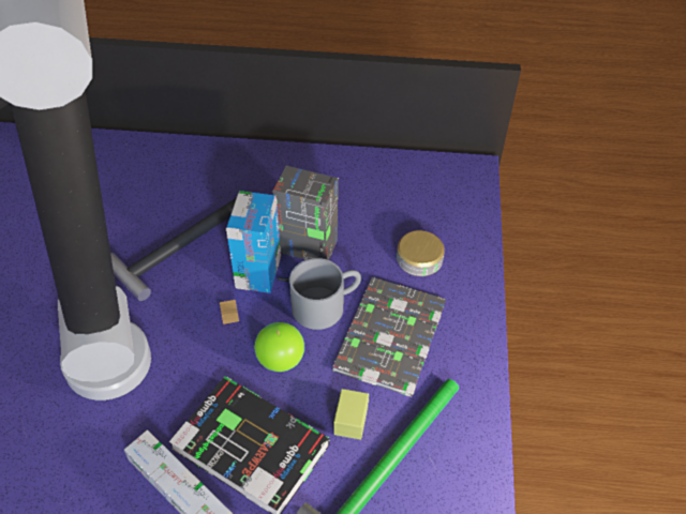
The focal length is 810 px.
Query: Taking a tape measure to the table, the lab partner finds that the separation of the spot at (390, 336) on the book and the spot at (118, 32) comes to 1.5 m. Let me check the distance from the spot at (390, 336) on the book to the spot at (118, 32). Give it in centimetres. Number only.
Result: 150
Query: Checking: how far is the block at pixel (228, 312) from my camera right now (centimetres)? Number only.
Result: 99
